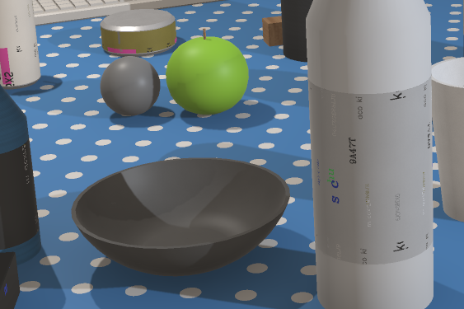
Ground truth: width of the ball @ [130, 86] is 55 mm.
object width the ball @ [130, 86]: 55 mm.
